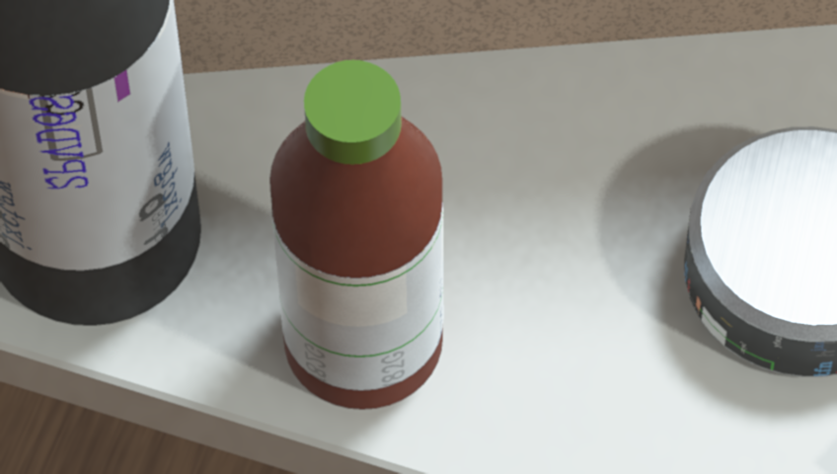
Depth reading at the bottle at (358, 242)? 1.055m
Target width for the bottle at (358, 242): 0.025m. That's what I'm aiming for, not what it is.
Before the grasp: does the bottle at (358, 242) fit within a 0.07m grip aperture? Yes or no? yes
